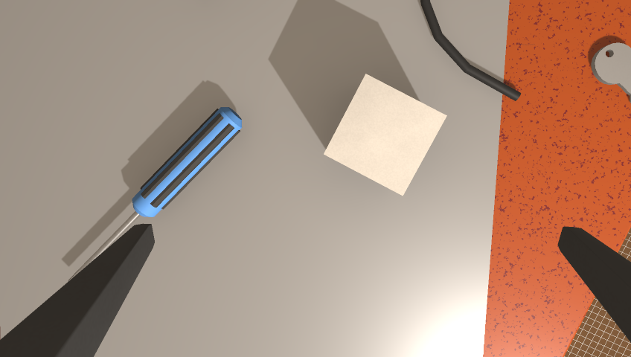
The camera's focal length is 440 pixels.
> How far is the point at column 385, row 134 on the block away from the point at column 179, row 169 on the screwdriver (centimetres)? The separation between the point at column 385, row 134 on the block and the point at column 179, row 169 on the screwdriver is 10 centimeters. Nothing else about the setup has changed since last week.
10 centimeters
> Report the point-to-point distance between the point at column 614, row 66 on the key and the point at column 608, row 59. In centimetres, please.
0.4 centimeters
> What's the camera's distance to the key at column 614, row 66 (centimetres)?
20.6 centimeters
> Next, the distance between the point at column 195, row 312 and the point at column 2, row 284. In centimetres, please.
10.8 centimeters
